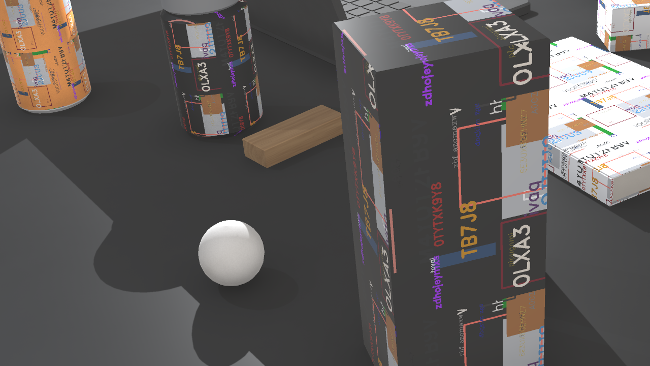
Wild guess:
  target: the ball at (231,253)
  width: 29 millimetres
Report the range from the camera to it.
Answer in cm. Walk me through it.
Real size ≈ 3.9 cm
Opposite edges: (201, 238), (260, 267)
Size in pixels = sqrt((260 - 201)^2 + (267 - 238)^2) = 66 px
Focal length ≈ 940 px
Depth = focal length * real size / size in pixels = 940 * 3.9 / 66 = 55.5 cm
